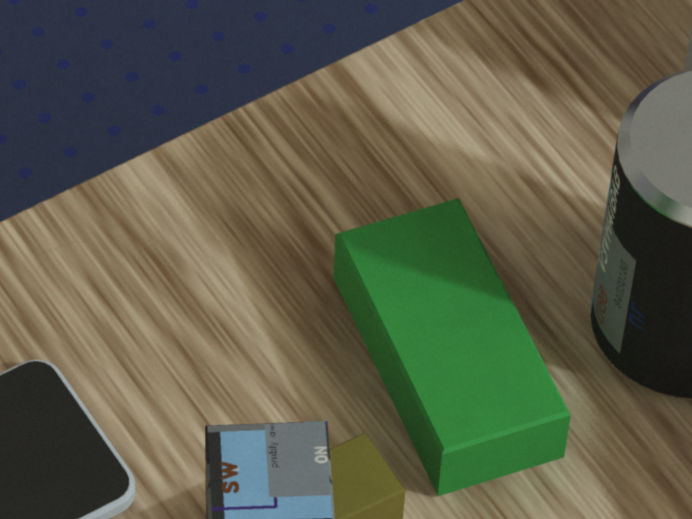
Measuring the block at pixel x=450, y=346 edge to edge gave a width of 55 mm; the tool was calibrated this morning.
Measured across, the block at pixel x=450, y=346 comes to 55 mm.
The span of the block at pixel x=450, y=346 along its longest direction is 108 mm.
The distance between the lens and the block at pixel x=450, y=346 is 1153 mm.
